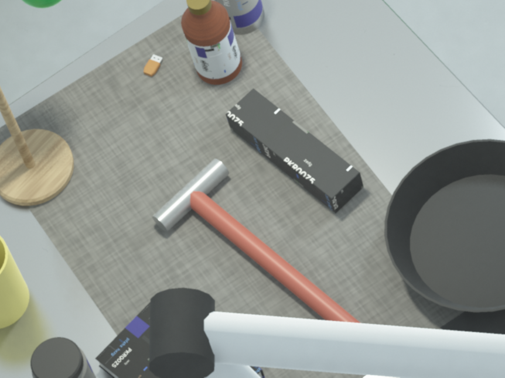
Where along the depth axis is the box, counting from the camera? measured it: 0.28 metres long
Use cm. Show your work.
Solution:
Physical span = 28.0 cm, as given
Edges: (236, 103), (352, 197)
Apparent span = √((352 − 236)² + (197 − 103)²) = 149 px
Focal length ≈ 2610 px
Depth = focal length × physical span / apparent span = 2610 × 28.0 / 149 = 490.5 cm
